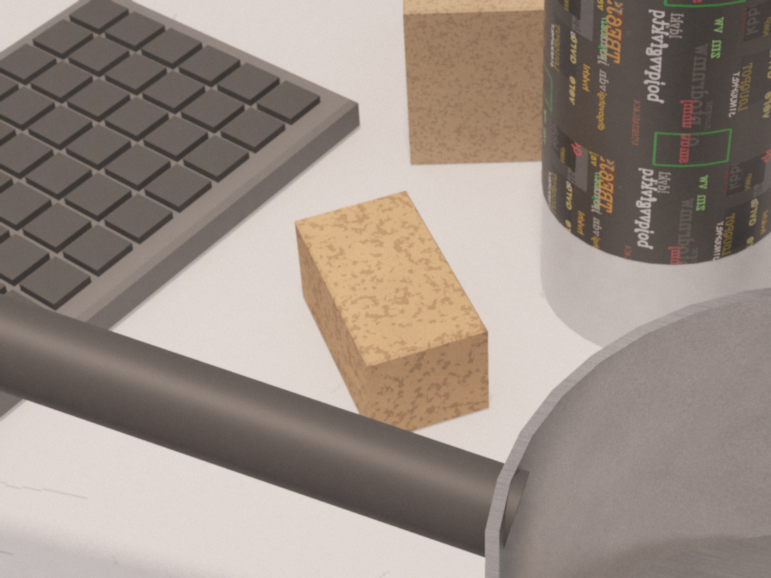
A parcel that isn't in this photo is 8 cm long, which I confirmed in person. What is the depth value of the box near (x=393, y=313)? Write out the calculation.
Physical span ≈ 7.5 cm
Opposite edges: (344, 207), (446, 420)
Apparent span = √((446 − 344)² + (420 − 207)²) = 236 px
Focal length ≈ 1760 px
Distance from the camera = focal length × physical span ÷ apparent span = 1760 × 7.5 ÷ 236 = 55.9 cm
